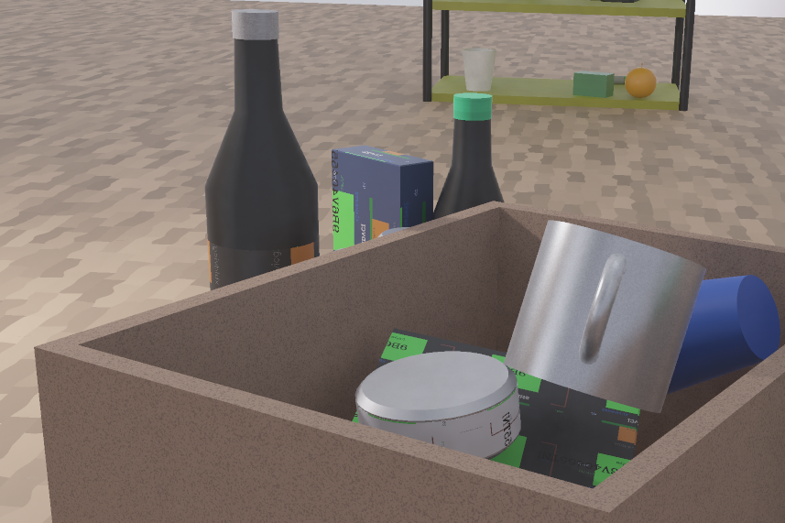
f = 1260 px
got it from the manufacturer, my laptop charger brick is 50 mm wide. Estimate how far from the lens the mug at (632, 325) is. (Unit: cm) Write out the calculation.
Physical size ≈ 8.5 cm
Edge pixels: (526, 291), (682, 339)
Apparent size = √((682 − 526)² + (339 − 291)²) = 163 px
Depth = focal length × physical size / apparent size = 1260 × 8.5 / 163 = 65.7 cm
